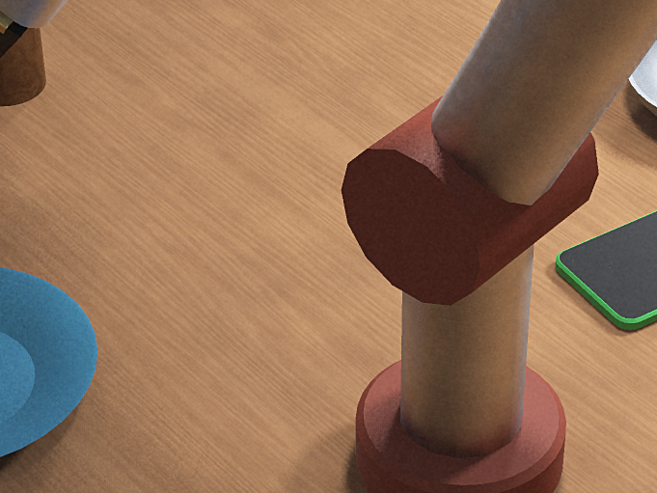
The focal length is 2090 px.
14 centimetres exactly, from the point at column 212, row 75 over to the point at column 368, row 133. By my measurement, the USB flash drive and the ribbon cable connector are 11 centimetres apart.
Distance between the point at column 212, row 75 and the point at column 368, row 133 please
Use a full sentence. As the crow flies, the point at column 212, row 75 to the point at column 368, row 133 is 14 centimetres.
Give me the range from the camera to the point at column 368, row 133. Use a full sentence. The camera is separated from the point at column 368, row 133 by 154.3 centimetres.
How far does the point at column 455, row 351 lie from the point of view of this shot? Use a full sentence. In camera coordinates, the point at column 455, row 351 has a depth of 117.9 centimetres.
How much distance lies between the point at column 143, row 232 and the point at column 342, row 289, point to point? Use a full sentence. Measured point to point, the point at column 143, row 232 and the point at column 342, row 289 are 15.2 centimetres apart.
